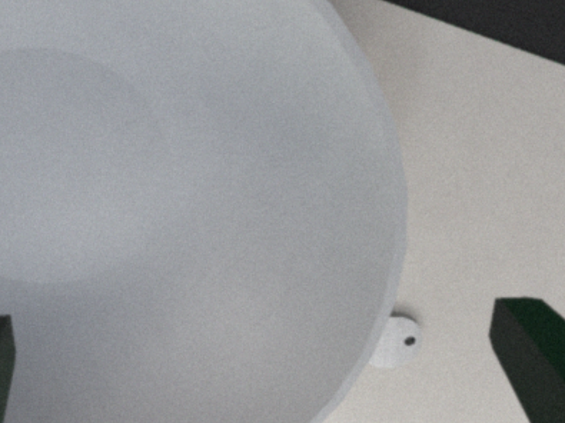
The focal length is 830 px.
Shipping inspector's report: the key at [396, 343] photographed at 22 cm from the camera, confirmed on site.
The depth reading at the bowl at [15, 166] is 18 cm.
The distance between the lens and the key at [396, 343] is 22 cm.
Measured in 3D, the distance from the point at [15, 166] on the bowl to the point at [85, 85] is 2.5 cm.
